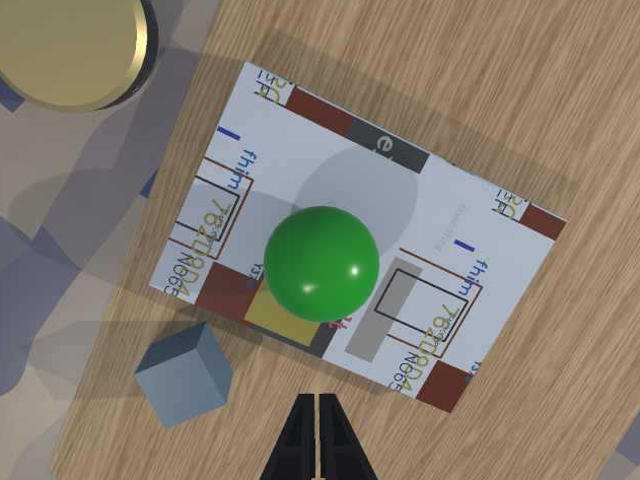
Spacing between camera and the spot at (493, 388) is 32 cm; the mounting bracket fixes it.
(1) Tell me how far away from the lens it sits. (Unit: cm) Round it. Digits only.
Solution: 32
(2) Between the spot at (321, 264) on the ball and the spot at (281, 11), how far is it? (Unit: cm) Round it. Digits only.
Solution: 12
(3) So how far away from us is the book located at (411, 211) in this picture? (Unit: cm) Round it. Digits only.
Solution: 27
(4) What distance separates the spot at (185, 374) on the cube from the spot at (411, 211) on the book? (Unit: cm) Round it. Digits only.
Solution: 13
